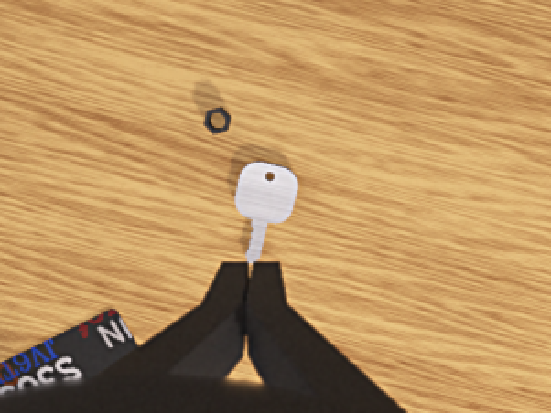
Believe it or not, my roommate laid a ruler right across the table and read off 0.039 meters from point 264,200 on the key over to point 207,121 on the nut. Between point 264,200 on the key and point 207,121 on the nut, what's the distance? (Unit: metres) 0.039 meters.
